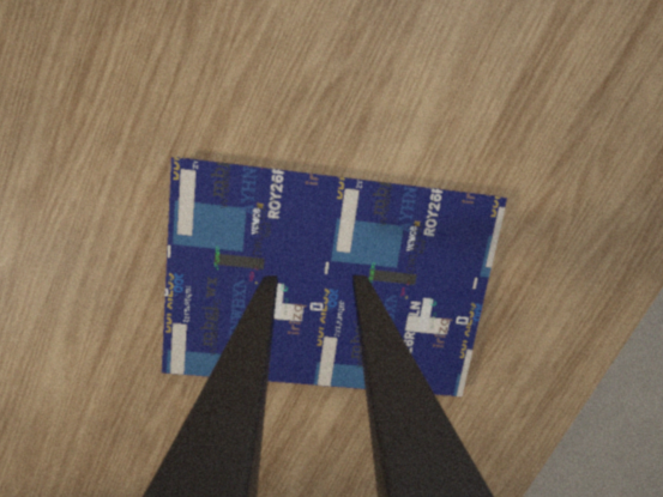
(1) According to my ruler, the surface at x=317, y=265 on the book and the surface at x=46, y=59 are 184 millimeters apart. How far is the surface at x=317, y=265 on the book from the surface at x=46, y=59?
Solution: 184 millimeters
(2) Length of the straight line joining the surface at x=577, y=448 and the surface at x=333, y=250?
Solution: 1379 millimeters
